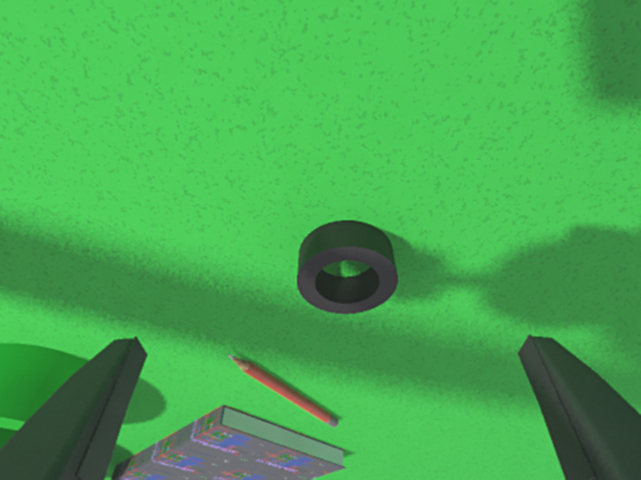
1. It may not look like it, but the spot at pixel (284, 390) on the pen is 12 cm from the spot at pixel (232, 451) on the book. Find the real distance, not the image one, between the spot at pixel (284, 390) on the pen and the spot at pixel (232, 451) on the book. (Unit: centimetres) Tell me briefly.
Based on your figure, 12 cm.
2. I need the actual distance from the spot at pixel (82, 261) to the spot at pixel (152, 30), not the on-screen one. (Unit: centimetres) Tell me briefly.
Straight line: 14.2 cm.
